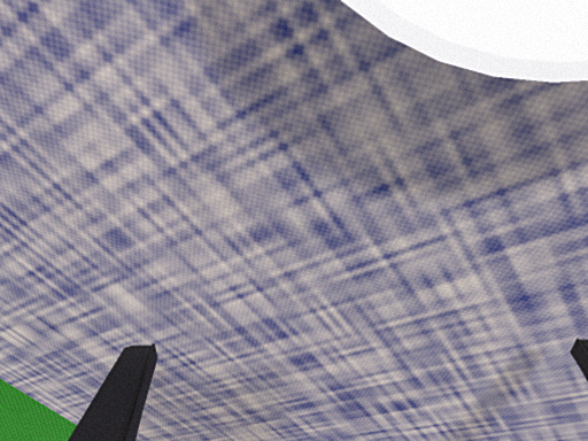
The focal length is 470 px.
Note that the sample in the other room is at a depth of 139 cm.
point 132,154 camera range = 11.1 cm
